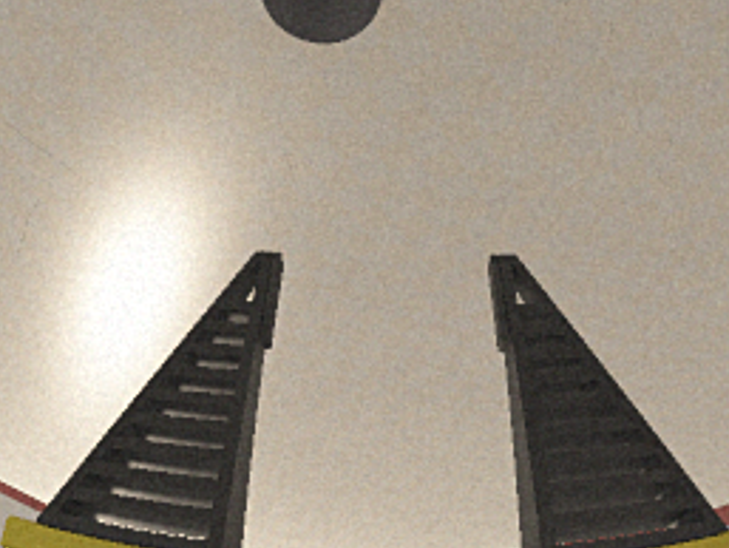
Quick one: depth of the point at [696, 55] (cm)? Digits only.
11.6
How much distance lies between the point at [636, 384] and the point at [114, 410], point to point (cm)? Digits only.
25.1
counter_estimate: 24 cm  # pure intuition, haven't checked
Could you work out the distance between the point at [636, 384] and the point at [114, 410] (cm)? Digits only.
25.1
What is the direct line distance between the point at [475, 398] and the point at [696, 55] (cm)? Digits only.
17
